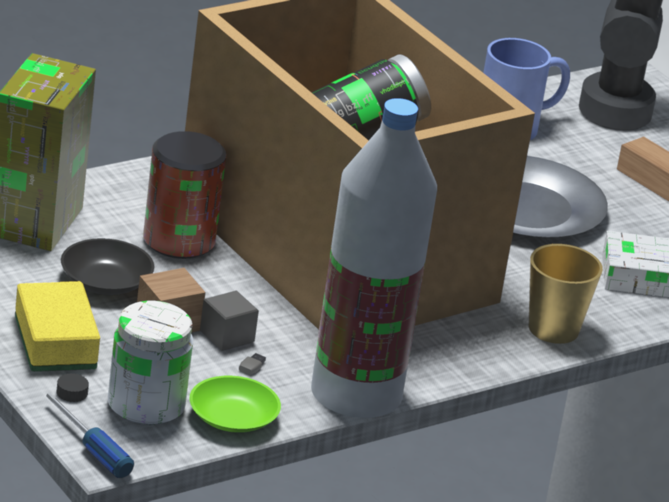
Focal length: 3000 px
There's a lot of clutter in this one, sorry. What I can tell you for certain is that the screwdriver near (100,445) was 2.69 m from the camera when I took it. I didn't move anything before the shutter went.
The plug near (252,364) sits 2.85 m from the camera.
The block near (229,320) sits 2.86 m from the camera.
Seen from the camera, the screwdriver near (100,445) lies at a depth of 2.69 m.
